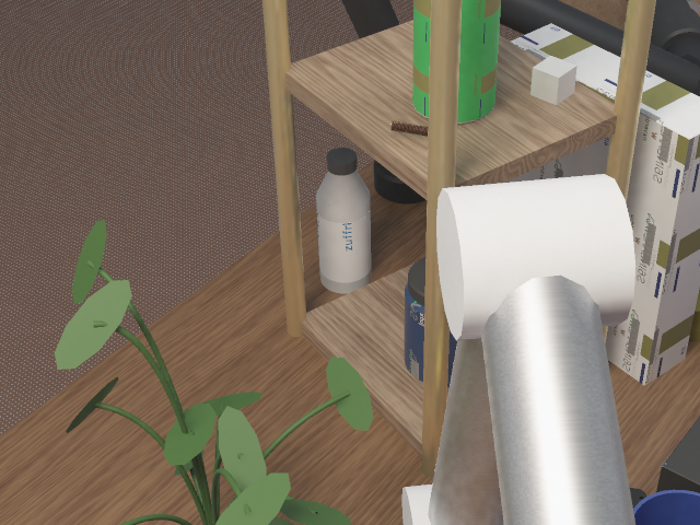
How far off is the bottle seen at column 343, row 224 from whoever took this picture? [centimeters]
121.2cm
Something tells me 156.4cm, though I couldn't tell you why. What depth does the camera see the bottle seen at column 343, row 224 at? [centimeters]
121.2cm
